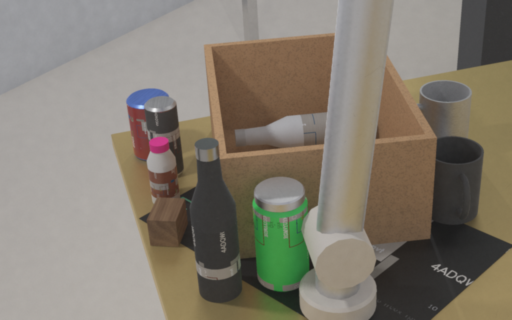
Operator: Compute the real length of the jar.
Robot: 15.6 centimetres
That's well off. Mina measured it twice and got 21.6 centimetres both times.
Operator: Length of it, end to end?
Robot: 21.6 centimetres
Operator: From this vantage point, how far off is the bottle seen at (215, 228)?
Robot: 145.2 centimetres
